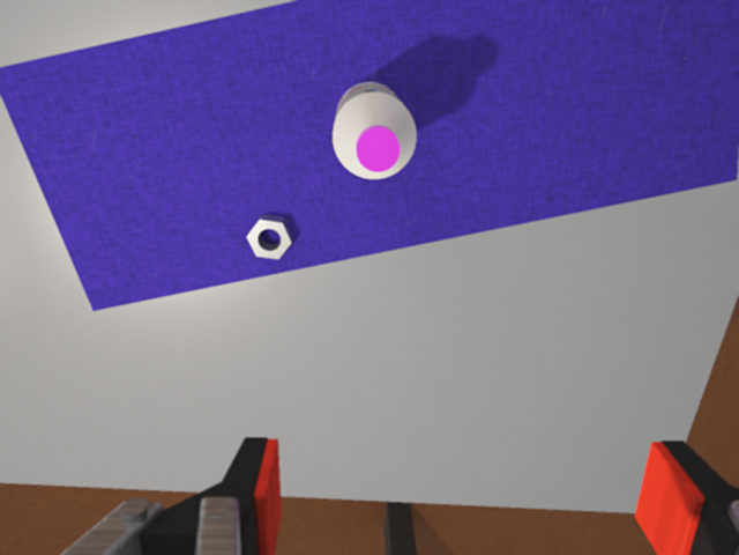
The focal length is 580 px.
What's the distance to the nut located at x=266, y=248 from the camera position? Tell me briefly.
The depth at the nut located at x=266, y=248 is 59.7 centimeters.
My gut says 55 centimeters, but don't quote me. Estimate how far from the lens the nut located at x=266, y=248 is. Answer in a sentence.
The distance between the lens and the nut located at x=266, y=248 is 59.7 centimeters.
